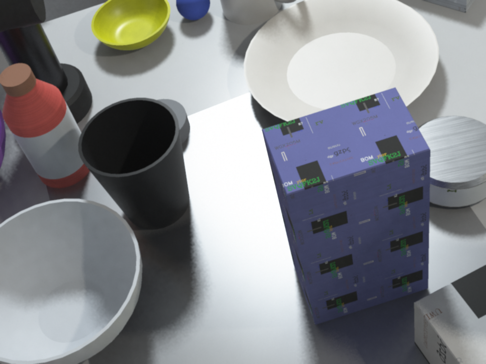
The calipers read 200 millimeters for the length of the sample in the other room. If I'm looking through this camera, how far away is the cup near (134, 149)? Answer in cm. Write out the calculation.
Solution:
Real span: about 12.3 cm
Edges: (104, 107), (186, 208)
Apparent span = sqrt((186 - 104)^2 + (208 - 107)^2) = 130 px
Focal length: about 800 px
Distance = focal length * real span / apparent span = 800 * 12.3 / 130 = 75.7 cm
